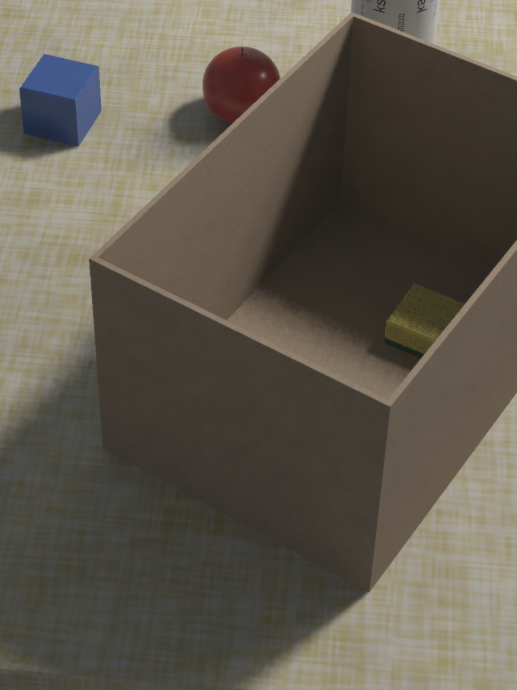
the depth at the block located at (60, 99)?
164 centimetres.

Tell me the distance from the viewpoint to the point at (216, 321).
121 centimetres.

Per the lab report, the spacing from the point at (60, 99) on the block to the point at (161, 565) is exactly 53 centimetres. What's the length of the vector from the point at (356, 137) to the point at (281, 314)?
18 centimetres.

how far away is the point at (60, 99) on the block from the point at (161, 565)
53 centimetres.

